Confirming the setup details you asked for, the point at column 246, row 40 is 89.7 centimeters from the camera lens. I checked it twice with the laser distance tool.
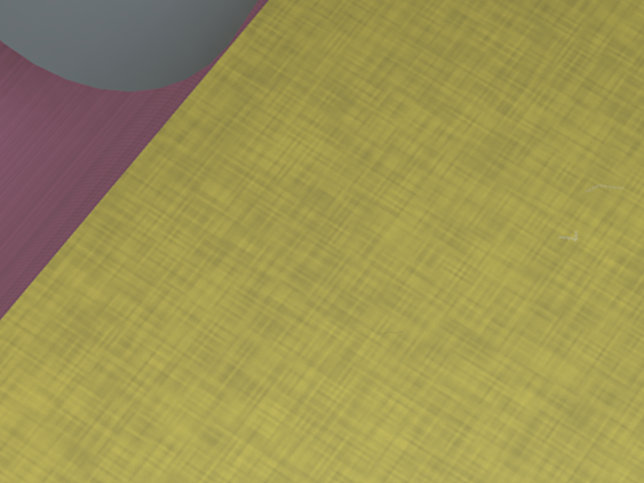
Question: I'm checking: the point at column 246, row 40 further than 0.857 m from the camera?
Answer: yep

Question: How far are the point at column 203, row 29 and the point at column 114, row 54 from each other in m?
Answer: 0.023

